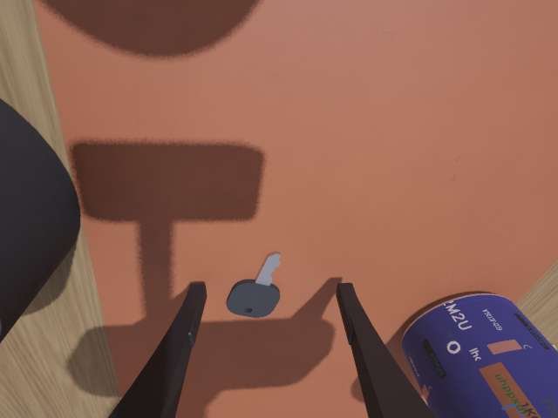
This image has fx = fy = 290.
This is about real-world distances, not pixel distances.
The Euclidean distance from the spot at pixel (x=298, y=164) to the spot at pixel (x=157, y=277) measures 0.091 metres.
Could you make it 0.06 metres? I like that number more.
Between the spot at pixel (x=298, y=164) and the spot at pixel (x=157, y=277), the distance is 0.091 metres.
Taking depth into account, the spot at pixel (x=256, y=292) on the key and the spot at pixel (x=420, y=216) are 0.09 metres apart.
